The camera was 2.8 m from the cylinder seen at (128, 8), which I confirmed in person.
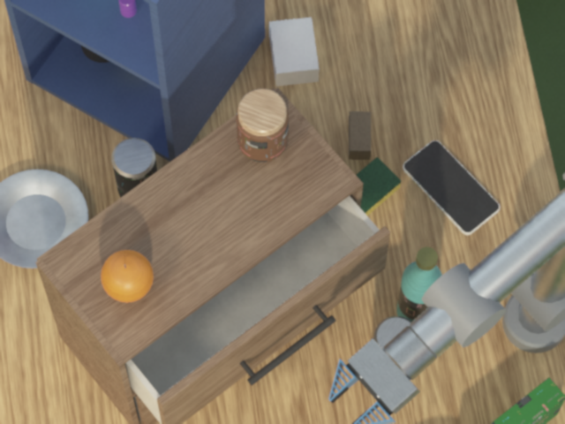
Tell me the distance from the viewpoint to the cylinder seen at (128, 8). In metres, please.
Measured from the camera, the cylinder seen at (128, 8) is 2.8 m away.
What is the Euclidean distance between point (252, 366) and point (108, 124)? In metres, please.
Measured point to point, point (252, 366) and point (108, 124) are 0.55 m apart.
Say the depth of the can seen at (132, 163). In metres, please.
The can seen at (132, 163) is at a depth of 2.91 m.
